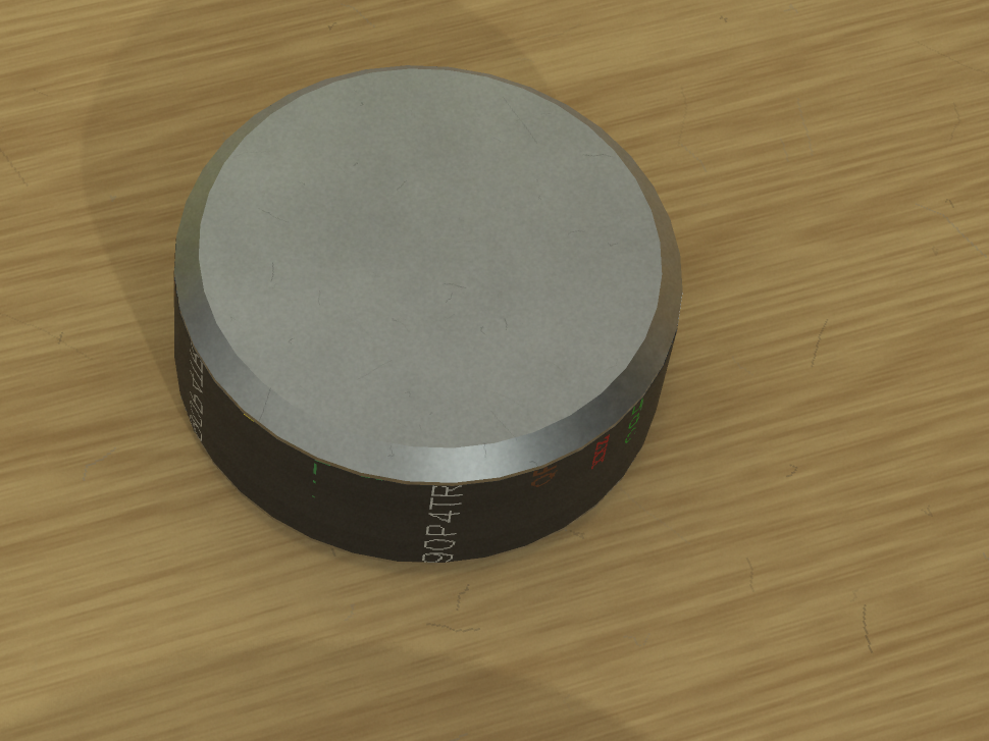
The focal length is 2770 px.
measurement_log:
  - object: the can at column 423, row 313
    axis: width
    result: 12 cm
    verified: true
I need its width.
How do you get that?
Physical span ≈ 12.0 cm (your figure)
There's nothing to calculate: the width is 12.0 cm.
